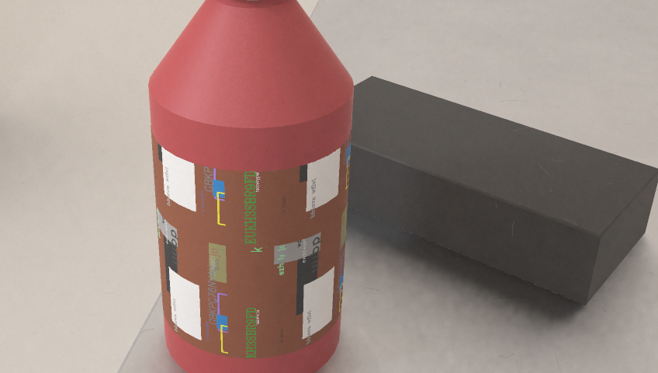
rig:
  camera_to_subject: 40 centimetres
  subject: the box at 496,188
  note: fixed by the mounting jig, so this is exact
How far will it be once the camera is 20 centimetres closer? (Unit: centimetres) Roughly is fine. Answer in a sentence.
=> It works out to 20 centimetres.
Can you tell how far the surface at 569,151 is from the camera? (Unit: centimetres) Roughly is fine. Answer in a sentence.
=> That's 43 centimetres.
